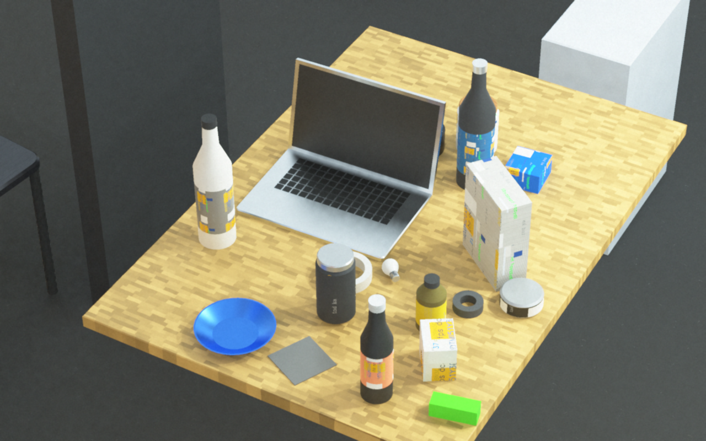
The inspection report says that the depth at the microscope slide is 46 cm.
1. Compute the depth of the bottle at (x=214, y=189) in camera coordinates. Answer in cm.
344
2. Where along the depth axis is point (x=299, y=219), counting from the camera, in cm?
359
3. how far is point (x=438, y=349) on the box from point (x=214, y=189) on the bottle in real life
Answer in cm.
57
